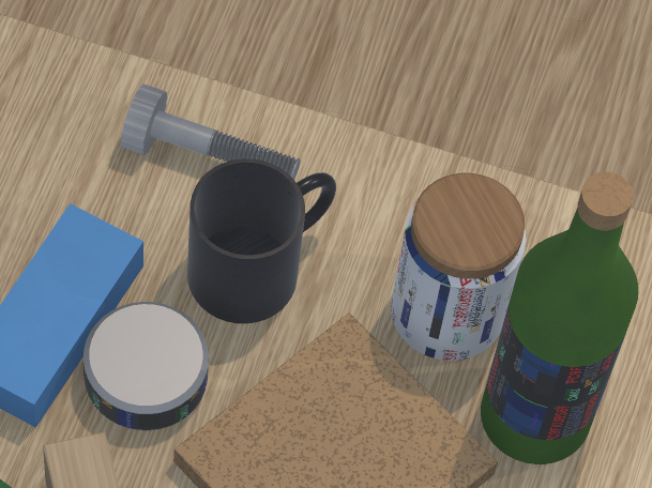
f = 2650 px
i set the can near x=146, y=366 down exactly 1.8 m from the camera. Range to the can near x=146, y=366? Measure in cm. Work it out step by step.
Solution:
Distance = 180.0 cm, as given
Answer: 180.0 cm
